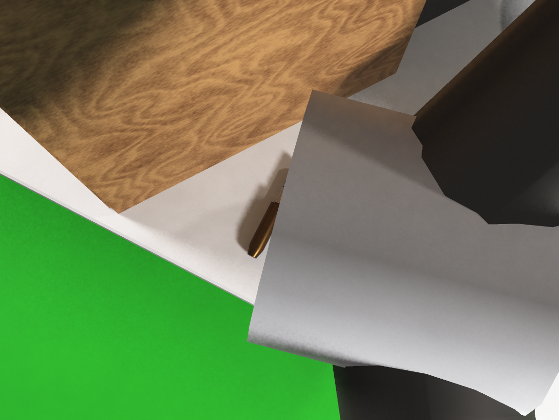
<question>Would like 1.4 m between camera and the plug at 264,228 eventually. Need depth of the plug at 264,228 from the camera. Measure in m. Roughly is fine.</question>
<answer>about 0.81 m</answer>
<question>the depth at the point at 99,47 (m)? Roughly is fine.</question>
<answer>about 0.46 m</answer>
